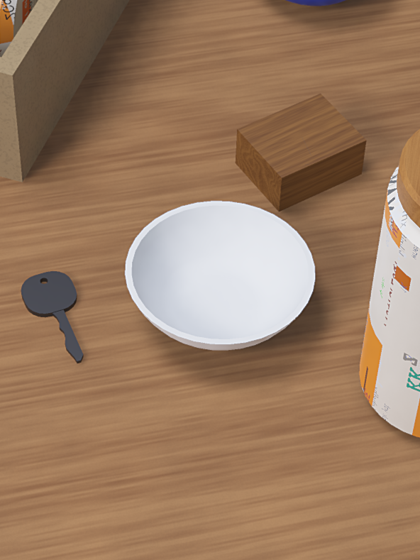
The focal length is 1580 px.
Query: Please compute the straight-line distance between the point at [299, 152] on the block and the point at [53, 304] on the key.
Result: 6 inches
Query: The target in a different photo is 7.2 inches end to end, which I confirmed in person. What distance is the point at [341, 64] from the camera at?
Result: 35.6 inches
